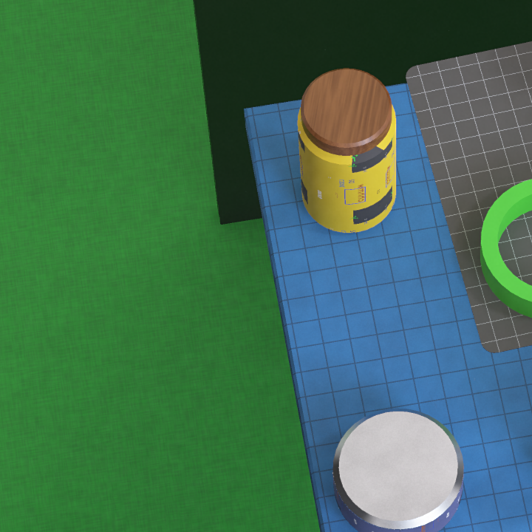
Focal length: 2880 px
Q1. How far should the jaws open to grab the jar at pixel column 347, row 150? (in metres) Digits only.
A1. 0.06

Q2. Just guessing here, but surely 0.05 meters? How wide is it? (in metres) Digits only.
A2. 0.06

